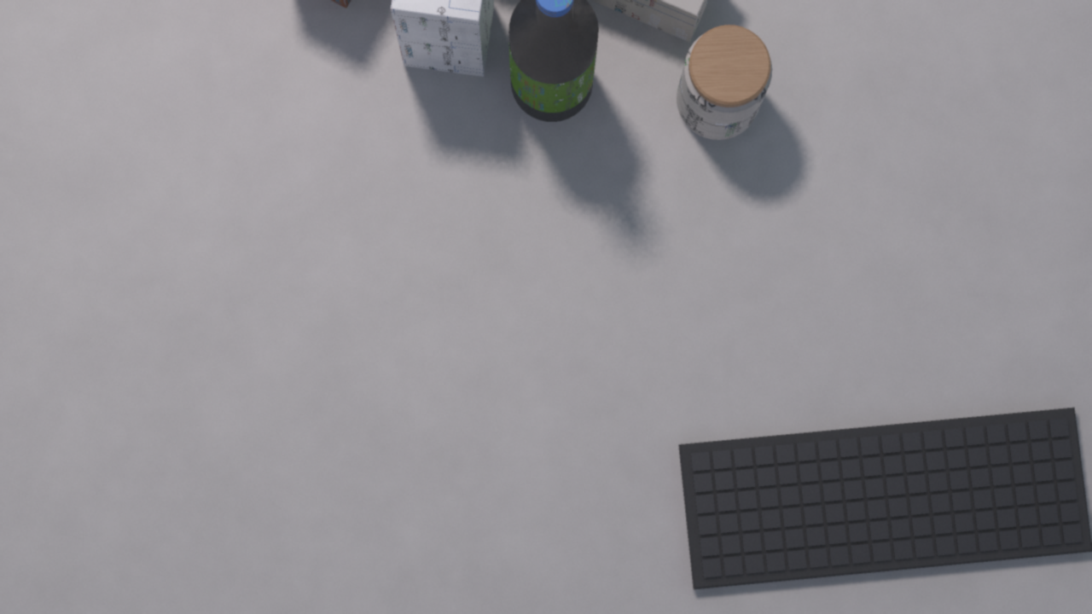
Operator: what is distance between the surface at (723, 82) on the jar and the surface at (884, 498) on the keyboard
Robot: 40 centimetres
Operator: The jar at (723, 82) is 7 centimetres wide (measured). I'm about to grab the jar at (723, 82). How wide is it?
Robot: 7 centimetres
